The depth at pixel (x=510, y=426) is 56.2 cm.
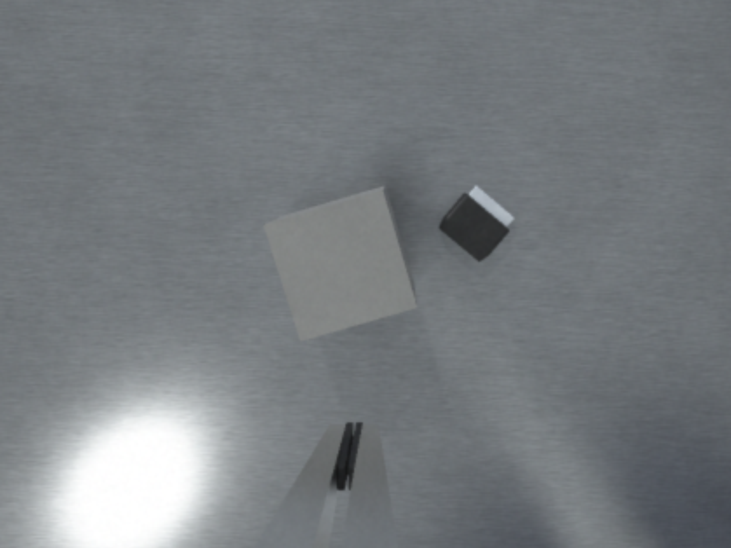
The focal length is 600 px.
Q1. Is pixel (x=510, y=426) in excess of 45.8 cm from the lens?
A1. Yes.

